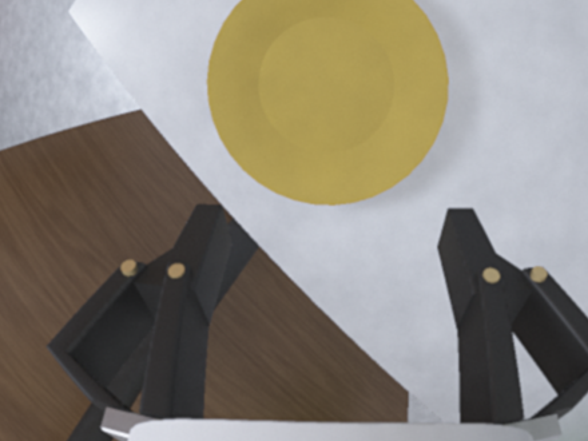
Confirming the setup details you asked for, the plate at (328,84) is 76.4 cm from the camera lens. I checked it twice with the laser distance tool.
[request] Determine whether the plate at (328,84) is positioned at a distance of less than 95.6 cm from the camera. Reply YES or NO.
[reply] YES
